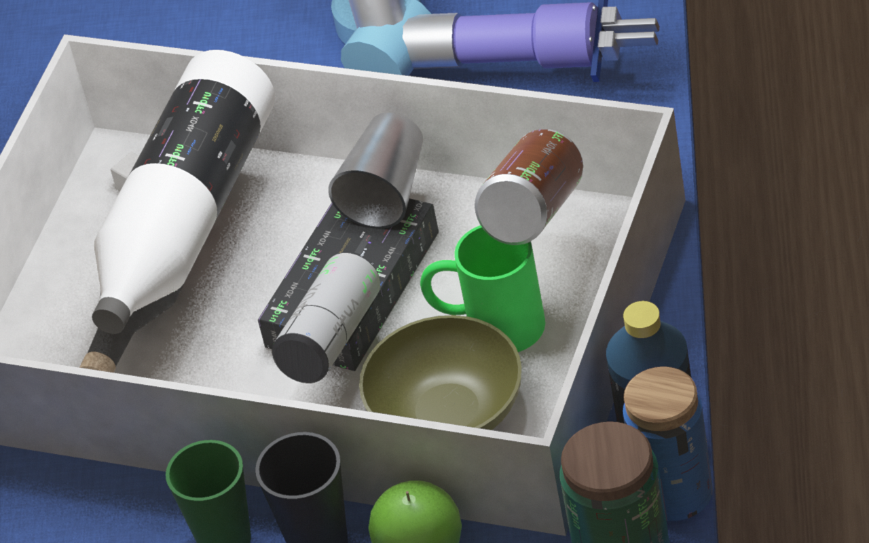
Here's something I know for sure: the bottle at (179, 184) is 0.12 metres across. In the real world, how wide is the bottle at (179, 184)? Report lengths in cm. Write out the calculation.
Real span ≈ 12.0 cm (your figure)
So the width is 12.0 cm.
